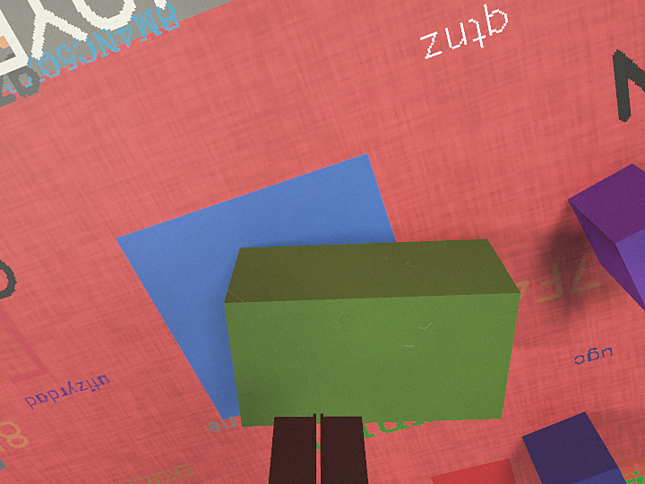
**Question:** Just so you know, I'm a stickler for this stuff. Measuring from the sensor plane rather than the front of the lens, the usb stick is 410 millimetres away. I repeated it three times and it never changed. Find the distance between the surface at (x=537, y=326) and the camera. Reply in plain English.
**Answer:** Along the camera's viewing axis, the surface at (x=537, y=326) is 224 millimetres out.

